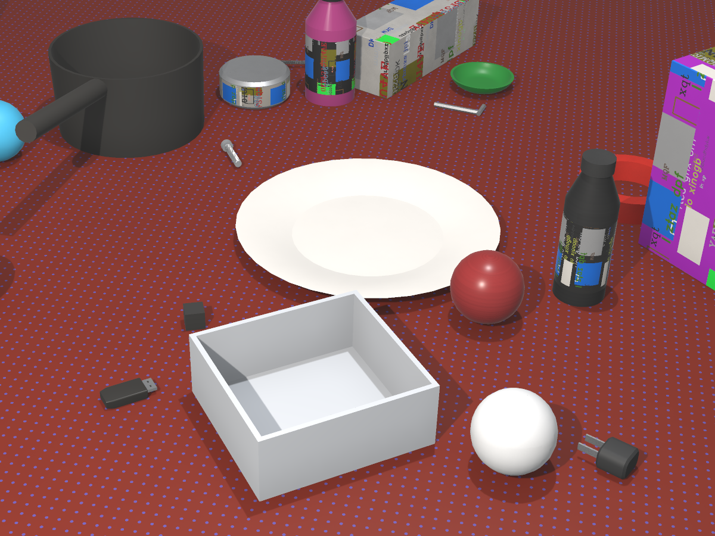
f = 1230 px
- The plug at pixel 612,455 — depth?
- approximately 94.2 cm
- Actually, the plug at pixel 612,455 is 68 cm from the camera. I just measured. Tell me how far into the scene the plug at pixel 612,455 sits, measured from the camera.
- 68 cm
